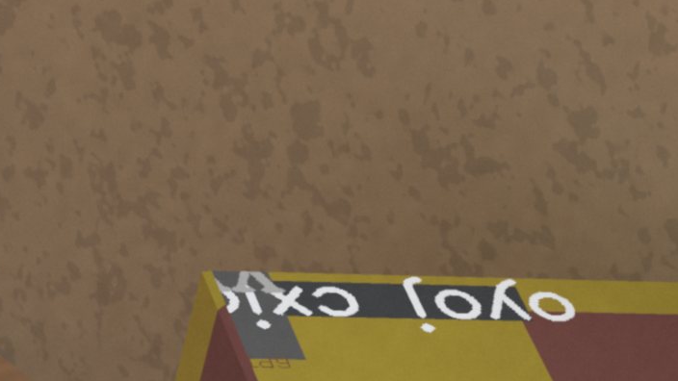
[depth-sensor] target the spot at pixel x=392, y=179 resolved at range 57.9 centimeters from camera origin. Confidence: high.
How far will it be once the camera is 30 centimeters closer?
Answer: That comes to 27.9 centimeters.
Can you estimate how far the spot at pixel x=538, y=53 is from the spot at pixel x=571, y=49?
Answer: 0.6 centimeters
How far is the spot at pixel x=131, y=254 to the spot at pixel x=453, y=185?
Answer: Straight line: 6.8 centimeters.
